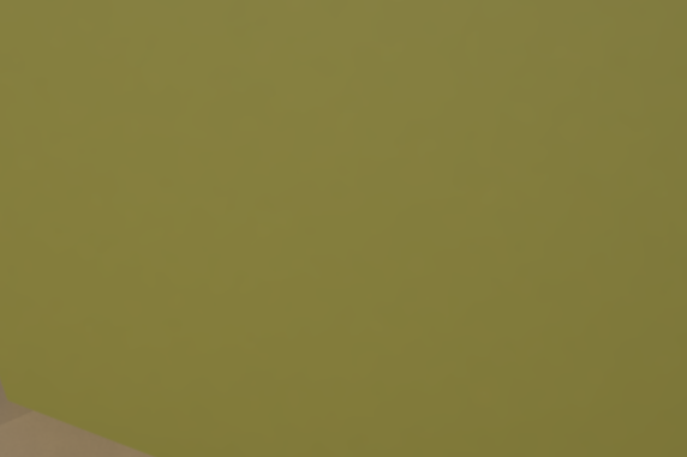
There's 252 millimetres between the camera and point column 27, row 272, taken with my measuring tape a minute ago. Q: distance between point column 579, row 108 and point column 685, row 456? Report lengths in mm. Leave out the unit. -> 92
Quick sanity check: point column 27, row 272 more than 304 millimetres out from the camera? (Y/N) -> N
